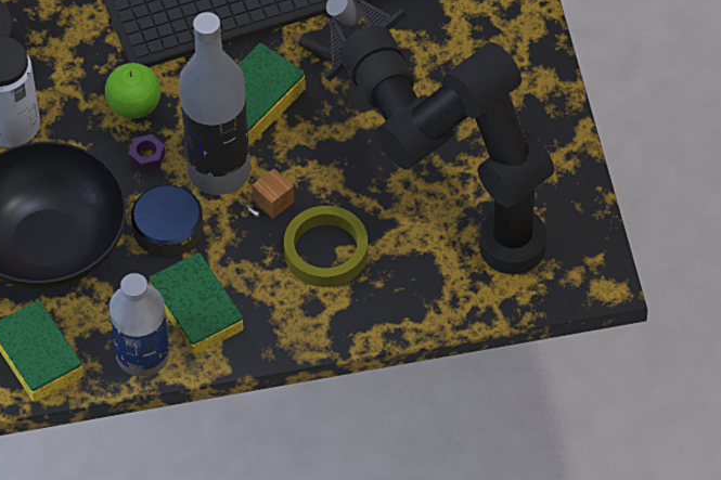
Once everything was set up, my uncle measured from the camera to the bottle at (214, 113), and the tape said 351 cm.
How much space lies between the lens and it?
351 cm
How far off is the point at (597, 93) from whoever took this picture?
~439 cm
